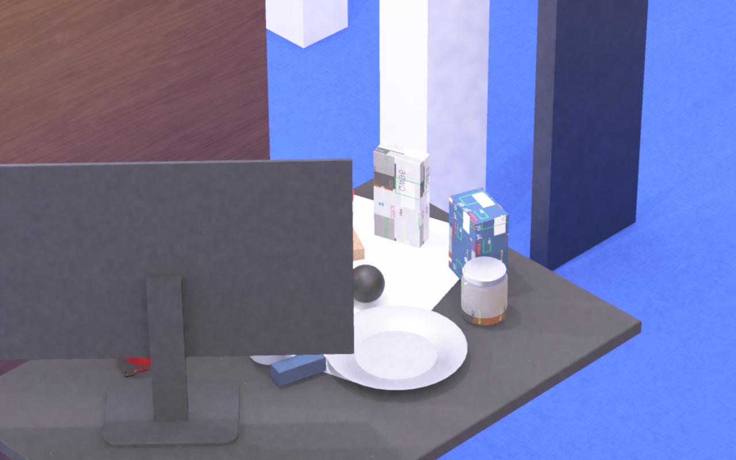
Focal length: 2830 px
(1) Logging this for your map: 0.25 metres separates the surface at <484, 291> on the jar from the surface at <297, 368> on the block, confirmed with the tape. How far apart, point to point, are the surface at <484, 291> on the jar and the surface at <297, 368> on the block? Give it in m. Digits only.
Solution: 0.25
